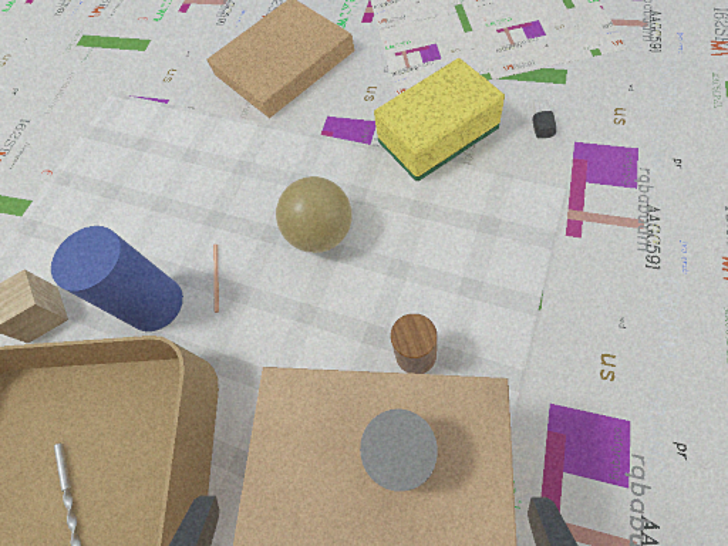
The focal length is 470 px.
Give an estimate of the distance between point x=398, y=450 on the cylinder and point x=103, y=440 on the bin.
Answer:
245 mm
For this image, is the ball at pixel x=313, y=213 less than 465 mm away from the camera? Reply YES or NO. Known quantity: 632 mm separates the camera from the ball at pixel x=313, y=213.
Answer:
NO
